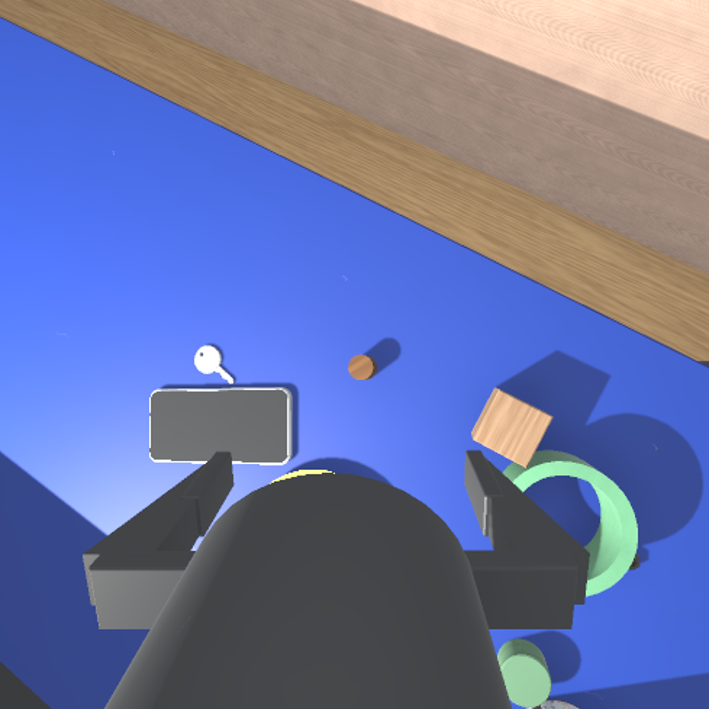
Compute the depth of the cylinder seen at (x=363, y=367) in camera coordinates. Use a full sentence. The cylinder seen at (x=363, y=367) is at a depth of 0.389 metres.
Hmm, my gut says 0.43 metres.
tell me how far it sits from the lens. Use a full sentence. Along the camera's viewing axis, the cylinder seen at (x=363, y=367) is 0.389 metres out.
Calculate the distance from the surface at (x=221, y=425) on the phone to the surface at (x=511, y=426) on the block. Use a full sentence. In the real scene, the surface at (x=221, y=425) on the phone and the surface at (x=511, y=426) on the block are separated by 0.264 metres, point to point.
